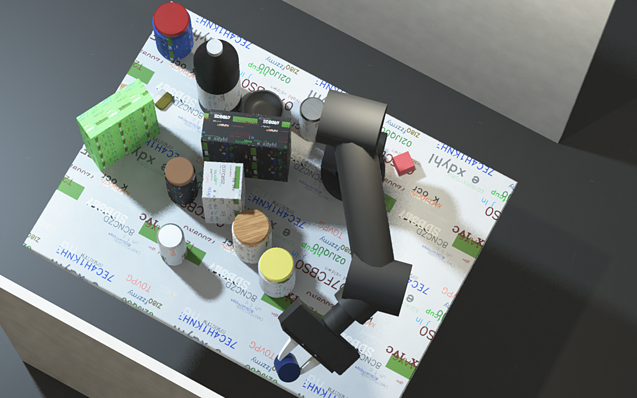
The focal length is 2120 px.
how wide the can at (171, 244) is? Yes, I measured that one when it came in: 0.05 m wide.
0.05 m

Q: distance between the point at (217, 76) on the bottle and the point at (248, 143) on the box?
about 0.14 m

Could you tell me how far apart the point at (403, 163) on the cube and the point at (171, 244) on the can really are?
about 0.49 m

